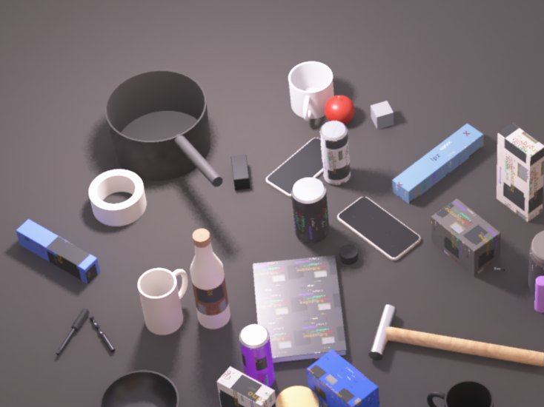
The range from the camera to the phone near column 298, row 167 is 375 centimeters.
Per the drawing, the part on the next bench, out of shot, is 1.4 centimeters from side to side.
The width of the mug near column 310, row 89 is 9 centimeters.
